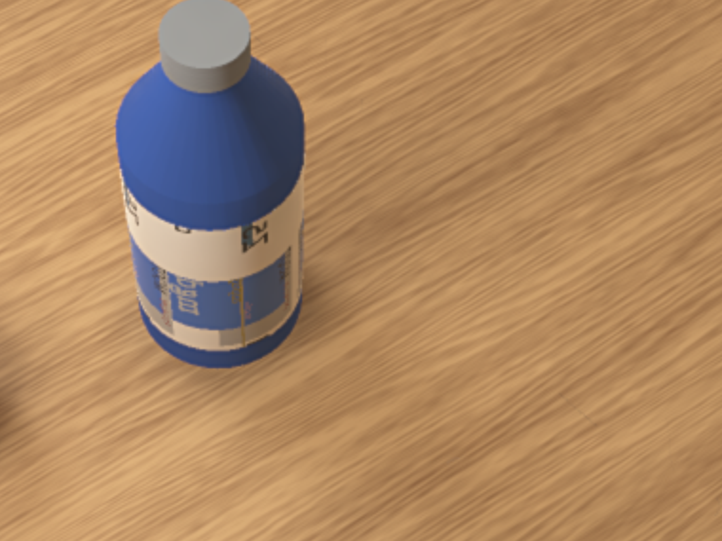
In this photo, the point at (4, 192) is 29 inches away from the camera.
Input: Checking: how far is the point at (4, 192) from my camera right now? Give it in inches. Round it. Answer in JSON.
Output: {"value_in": 29}
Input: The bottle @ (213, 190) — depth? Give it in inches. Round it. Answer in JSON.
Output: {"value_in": 23}
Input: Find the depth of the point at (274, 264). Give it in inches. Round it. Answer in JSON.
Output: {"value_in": 25}
